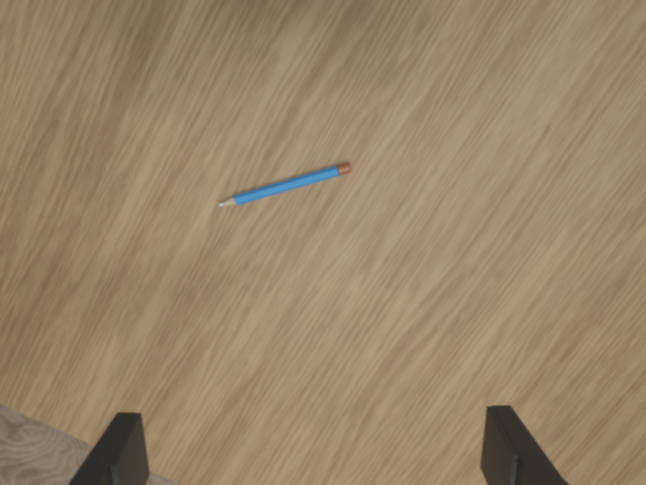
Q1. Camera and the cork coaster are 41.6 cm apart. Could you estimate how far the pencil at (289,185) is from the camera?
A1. 41.1 cm.

